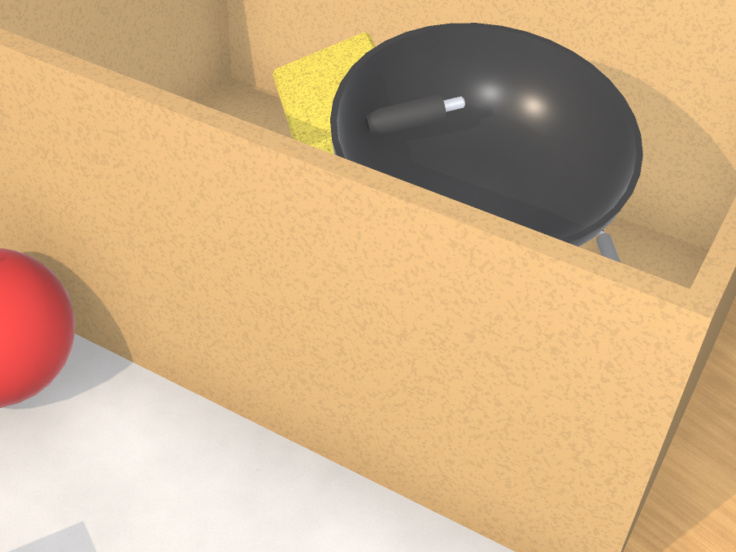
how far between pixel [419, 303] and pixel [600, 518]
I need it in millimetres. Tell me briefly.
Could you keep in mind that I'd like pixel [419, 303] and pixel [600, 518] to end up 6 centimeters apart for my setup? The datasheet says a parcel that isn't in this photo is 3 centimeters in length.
Just about 115 mm.
